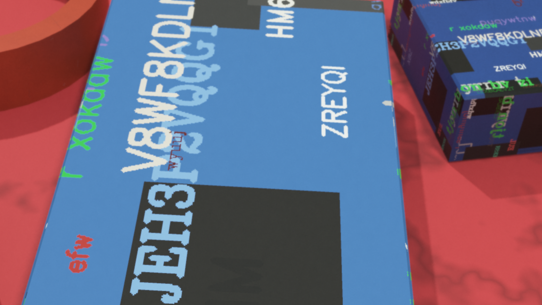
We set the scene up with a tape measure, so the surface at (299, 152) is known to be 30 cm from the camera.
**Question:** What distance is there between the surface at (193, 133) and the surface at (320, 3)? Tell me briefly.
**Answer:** 9.5 cm

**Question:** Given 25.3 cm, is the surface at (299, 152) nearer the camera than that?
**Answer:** no

